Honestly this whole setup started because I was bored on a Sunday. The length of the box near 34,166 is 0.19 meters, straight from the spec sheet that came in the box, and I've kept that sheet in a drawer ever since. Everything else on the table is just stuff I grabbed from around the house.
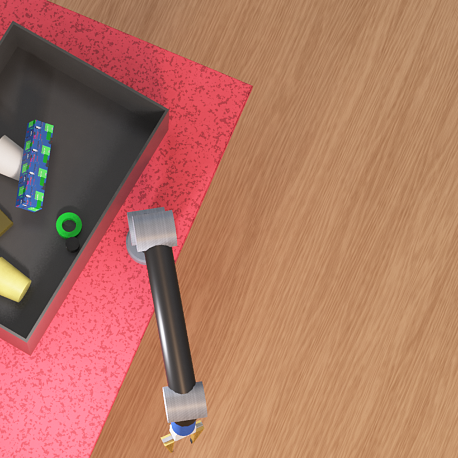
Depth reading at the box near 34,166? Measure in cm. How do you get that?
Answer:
True size: about 19.0 cm (given)
Endpoints: (28, 209), (40, 121)
Size in pixels = sqrt((40 - 28)^2 + (209 - 121)^2) = 89 px
Focal length: about 2390 px
Depth = focal length * true size / size in pixels = 2390 * 19.0 / 89 = 510.2 cm
